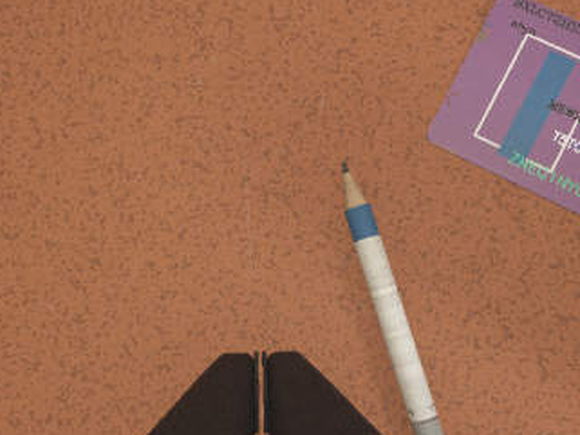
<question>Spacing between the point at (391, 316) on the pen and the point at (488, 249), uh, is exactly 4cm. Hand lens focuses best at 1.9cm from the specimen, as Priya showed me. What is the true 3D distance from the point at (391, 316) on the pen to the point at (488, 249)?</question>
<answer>4cm</answer>
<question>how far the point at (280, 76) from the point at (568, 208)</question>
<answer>10cm</answer>
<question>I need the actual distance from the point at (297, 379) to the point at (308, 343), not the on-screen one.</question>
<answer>9cm</answer>
